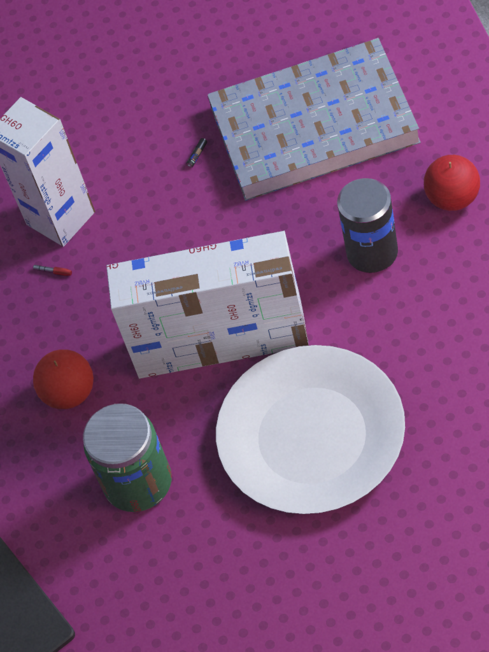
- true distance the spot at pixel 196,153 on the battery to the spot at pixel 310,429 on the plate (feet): 1.5
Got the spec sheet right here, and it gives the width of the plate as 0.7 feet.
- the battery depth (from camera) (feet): 7.5
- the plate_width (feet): 0.7
